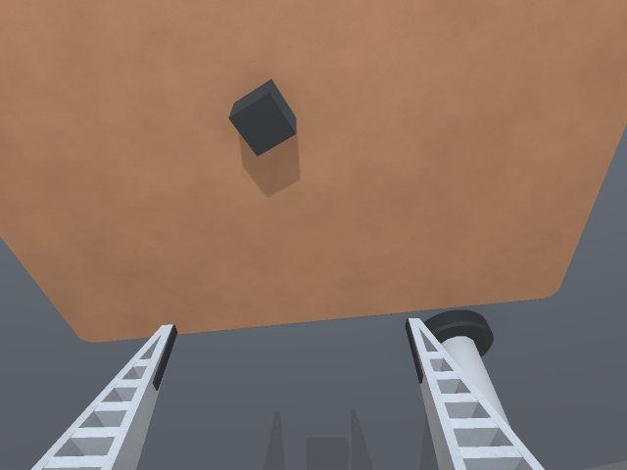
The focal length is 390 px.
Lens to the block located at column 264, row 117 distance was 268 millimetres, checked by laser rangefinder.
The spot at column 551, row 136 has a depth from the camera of 321 millimetres.
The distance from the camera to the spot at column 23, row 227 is 359 millimetres.
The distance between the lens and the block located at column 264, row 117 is 268 millimetres.
